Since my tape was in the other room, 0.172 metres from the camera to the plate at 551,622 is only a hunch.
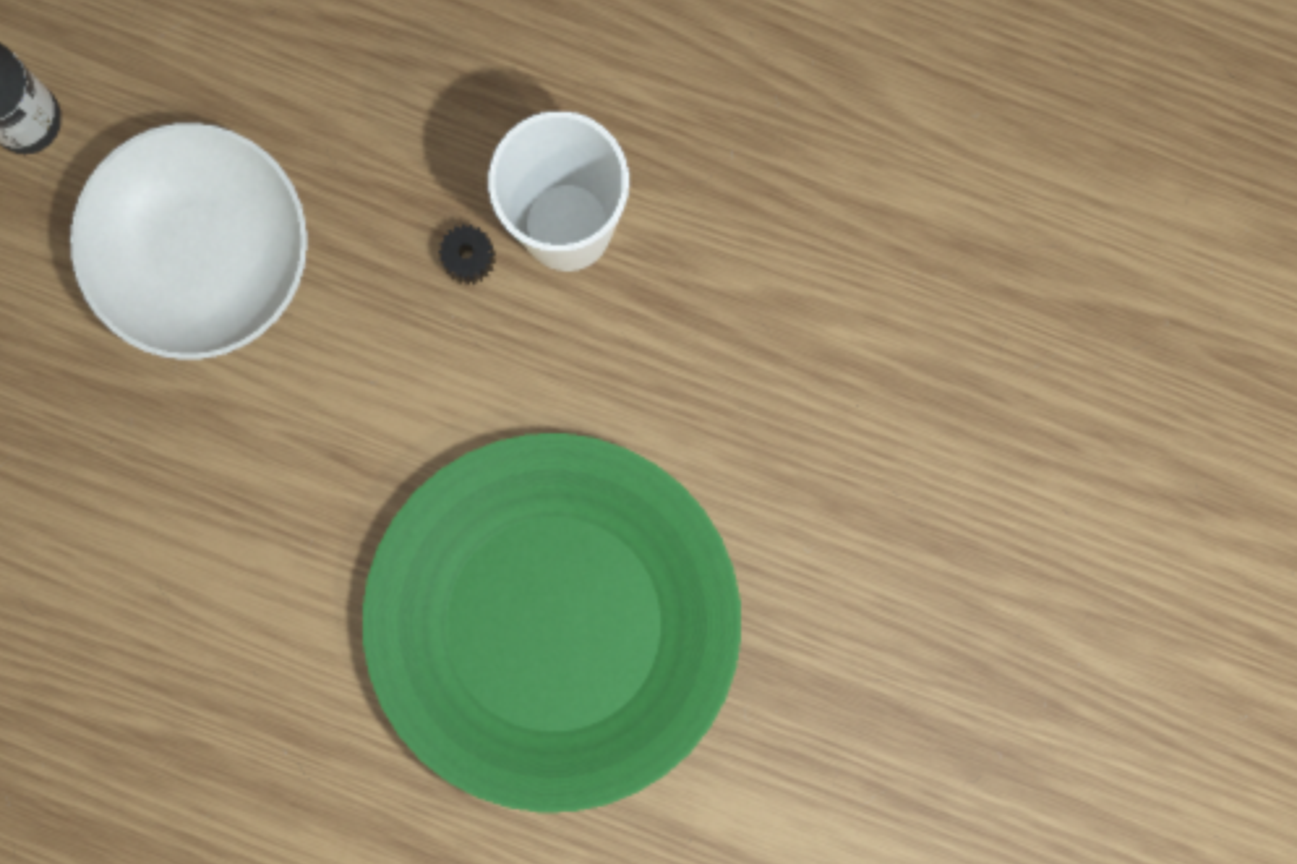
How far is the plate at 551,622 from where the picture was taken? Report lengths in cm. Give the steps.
Real size ≈ 21.2 cm
Opposite edges: (364, 622), (739, 622)
Apparent size = 739 − 364 = 375 px
Focal length ≈ 1930 px
Depth = focal length × real size / apparent size = 1930 × 21.2 / 375 = 109.1 cm
